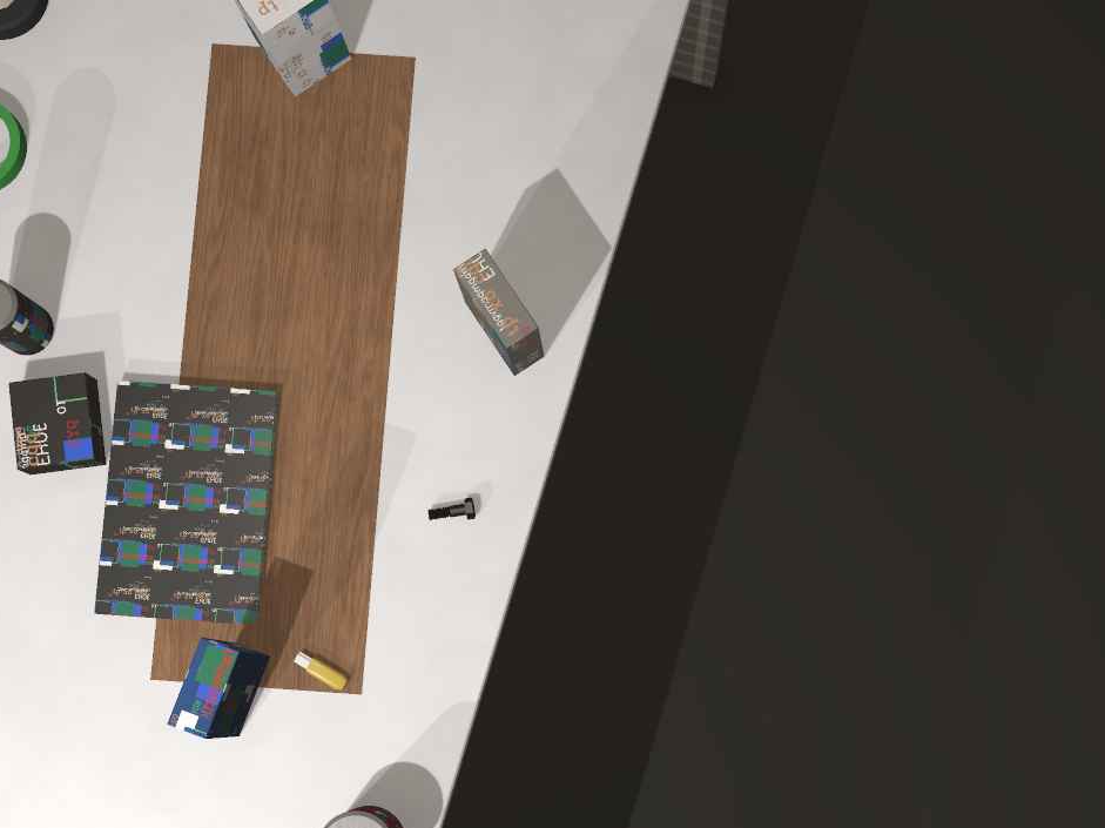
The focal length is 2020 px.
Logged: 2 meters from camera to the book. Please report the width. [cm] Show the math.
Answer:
Depth ≈ 200.0 cm (as stated)
Endpoints: (106, 495), (268, 510)
Apparent size = √((268 - 106)² + (510 - 495)²) = 163 px
Physical size = depth · apparent size / focal length = 200.0 · 163 / 2020 = 16.1 cm
